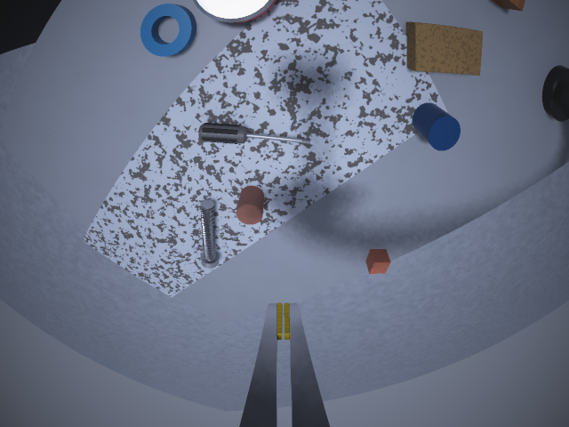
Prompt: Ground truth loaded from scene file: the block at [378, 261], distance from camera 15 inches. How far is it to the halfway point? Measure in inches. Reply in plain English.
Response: It works out to 7.5 inches.

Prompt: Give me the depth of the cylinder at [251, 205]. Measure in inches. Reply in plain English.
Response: The range from the camera to the cylinder at [251, 205] is 11.6 inches.

